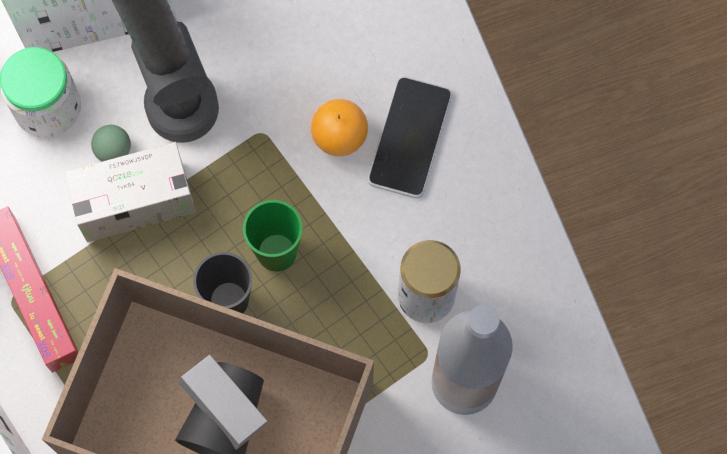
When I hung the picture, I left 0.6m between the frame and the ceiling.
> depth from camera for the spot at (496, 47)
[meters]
It's 2.68m away.
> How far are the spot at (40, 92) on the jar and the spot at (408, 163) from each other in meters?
approx 0.43m
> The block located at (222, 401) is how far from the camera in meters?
That's 1.77m.
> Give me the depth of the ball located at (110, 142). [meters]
1.9m, roughly.
